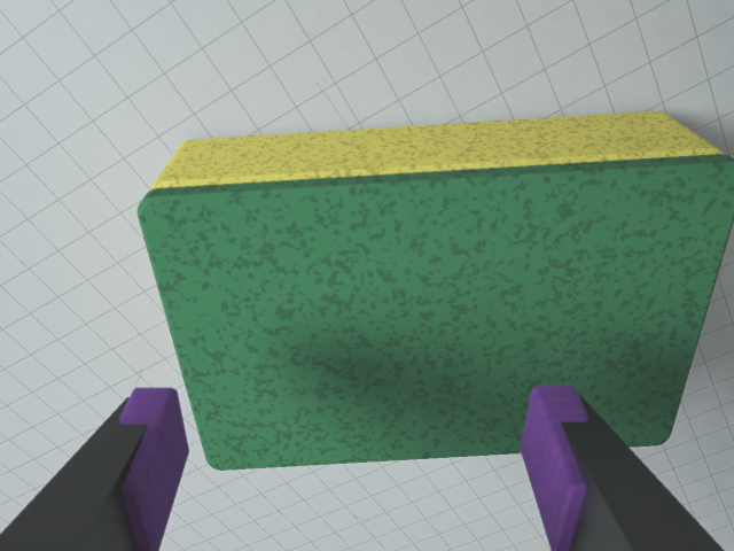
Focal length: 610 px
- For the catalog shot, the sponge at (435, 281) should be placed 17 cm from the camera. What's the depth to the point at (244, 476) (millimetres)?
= 197
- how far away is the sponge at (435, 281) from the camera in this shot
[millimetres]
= 119
